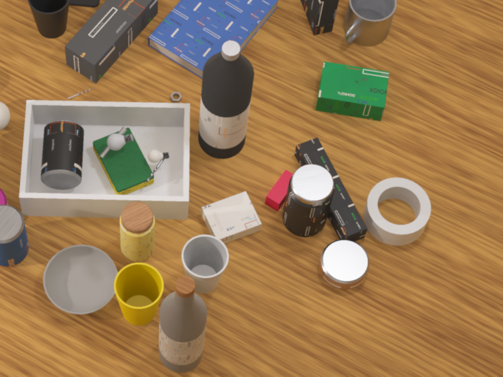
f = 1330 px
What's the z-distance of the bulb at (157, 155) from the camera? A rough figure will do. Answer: Approximately 2.4 m.
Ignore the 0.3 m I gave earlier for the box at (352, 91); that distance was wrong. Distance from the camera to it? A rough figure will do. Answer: About 2.5 m from the camera.
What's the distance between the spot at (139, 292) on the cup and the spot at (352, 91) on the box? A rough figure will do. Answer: My estimate is 0.6 m.
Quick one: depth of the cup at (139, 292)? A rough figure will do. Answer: Somewhere near 2.3 m.
